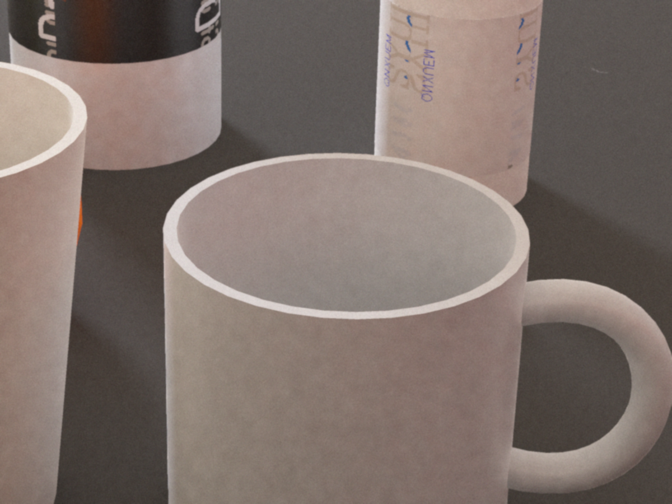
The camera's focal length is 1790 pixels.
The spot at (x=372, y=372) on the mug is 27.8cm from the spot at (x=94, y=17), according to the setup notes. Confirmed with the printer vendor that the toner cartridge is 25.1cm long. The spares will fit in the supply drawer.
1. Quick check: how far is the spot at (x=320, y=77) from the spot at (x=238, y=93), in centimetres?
4cm
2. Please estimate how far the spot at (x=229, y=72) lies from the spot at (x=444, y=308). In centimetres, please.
37.3cm
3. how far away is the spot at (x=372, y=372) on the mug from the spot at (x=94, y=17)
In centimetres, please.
27.8cm
